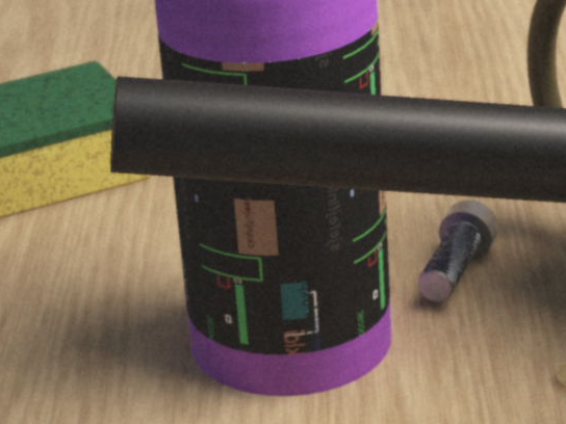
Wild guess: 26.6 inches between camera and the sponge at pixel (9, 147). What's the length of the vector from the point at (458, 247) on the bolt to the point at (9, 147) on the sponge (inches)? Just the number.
6.8
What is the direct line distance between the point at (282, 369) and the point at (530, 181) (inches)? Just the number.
6
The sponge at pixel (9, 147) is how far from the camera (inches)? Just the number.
23.6
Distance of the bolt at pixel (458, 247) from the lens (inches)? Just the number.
21.4
